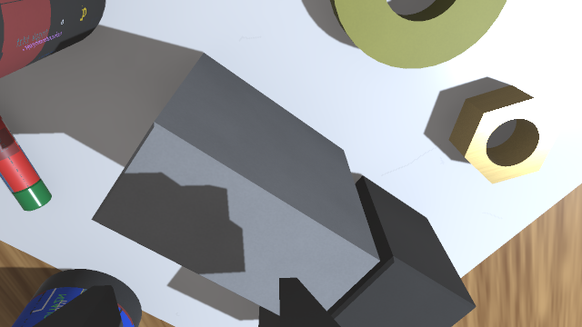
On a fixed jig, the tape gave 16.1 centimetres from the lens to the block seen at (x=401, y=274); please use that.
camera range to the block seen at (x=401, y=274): 16.1 centimetres
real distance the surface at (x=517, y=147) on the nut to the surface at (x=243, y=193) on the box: 14.9 centimetres
